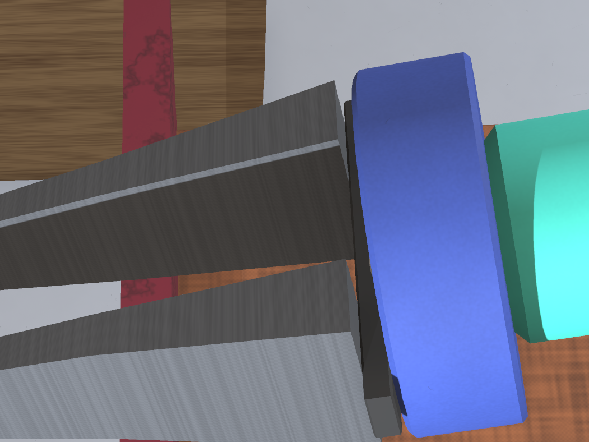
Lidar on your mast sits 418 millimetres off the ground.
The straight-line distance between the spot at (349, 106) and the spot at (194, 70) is 1242 millimetres.
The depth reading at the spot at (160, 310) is 364 millimetres.
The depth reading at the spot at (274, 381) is 360 millimetres.
